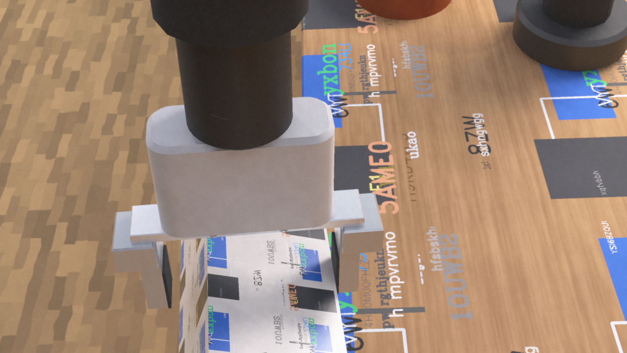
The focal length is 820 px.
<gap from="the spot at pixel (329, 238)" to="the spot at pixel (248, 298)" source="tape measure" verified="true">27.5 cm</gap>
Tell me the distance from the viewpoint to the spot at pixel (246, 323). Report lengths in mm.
500
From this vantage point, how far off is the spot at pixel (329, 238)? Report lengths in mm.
784
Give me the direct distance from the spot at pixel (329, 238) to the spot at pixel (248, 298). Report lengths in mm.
275
